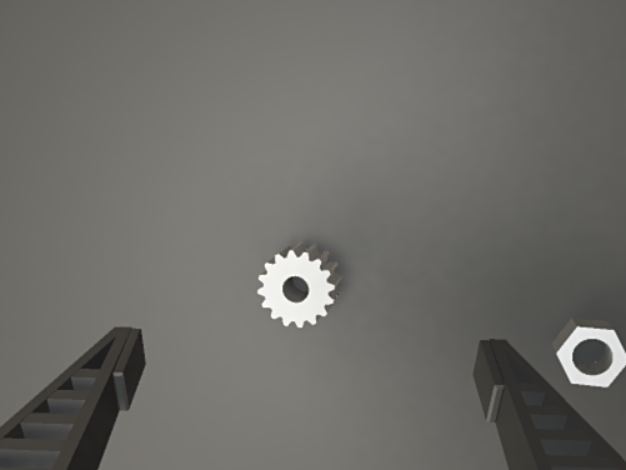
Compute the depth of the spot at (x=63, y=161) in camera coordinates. Around 242 millimeters.
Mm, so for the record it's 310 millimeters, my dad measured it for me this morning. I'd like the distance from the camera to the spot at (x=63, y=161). 310 millimeters.
